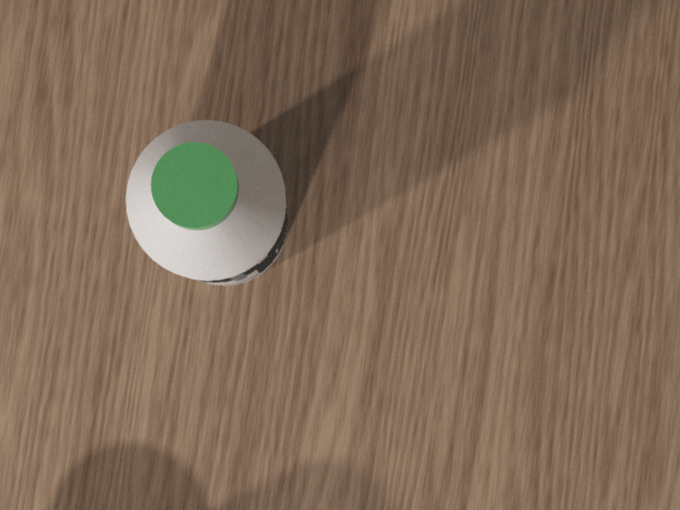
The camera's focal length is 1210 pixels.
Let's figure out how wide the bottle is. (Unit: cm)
6 centimeters
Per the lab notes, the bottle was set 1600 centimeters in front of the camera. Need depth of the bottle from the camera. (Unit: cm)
That 1600 centimeters doesn't fit this picture. I'd estimate 42 centimeters.
